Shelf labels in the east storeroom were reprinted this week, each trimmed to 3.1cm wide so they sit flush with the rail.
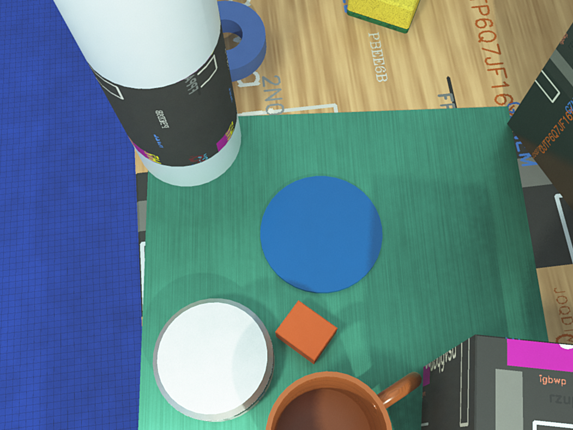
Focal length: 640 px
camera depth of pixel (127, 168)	148.4cm
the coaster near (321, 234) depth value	51.5cm
